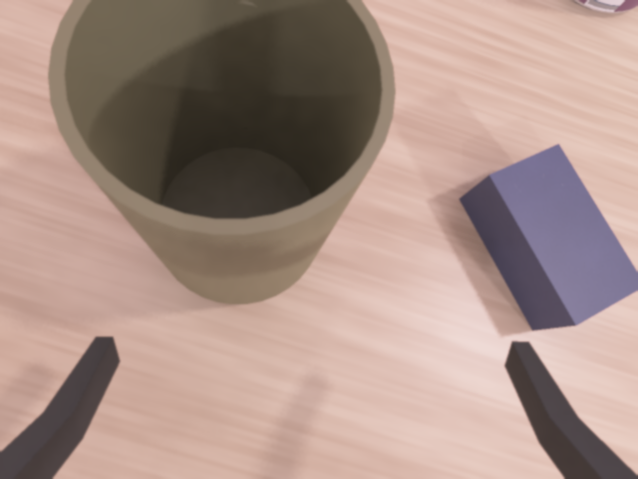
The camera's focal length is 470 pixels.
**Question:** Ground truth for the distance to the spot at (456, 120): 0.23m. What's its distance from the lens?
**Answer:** 0.23m

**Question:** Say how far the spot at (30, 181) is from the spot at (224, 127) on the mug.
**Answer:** about 0.084m

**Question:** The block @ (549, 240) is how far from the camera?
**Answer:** about 0.188m

